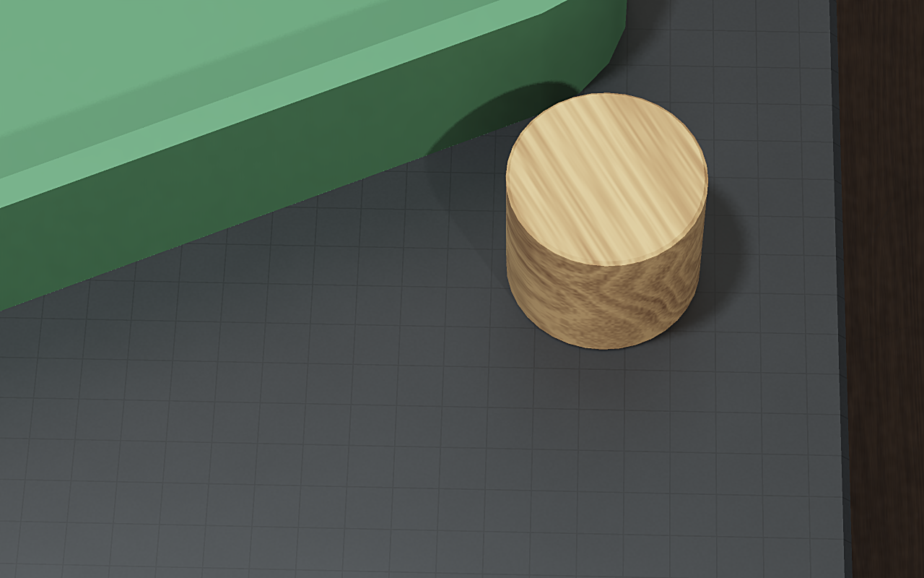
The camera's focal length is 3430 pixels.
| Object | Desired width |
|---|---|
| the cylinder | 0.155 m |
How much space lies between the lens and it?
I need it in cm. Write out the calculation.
True size ≈ 4.5 cm
Opposite edges: (506, 211), (703, 230)
Size in pixels = √((703 − 506)² + (230 − 211)²) = 198 px
Distance = focal length × true size ÷ size in pixels = 3430 × 4.5 ÷ 198 = 78.0 cm
